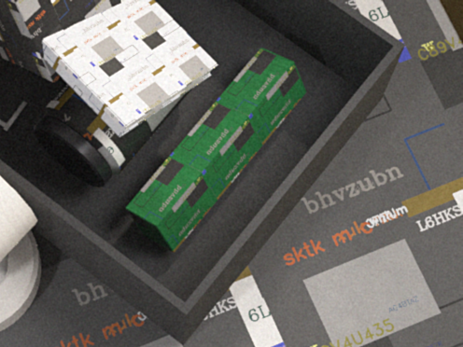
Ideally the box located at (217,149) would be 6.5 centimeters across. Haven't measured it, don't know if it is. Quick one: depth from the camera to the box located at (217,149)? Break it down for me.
Real span: about 5.8 cm
Opposite edges: (194, 128), (243, 168)
Span in pixels = sqrt((243 - 194)^2 + (168 - 128)^2) = 63 px
Focal length: about 1310 px
Distance from the camera = focal length * real span / span in pixels = 1310 * 5.8 / 63 = 120.6 cm
